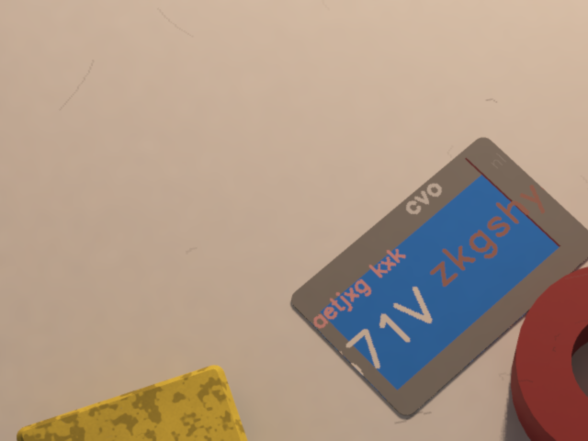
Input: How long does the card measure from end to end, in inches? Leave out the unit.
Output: 3
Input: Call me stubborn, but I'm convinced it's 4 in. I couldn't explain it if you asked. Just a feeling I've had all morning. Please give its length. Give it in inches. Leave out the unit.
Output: 3
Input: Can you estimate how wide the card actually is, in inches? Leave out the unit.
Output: 2
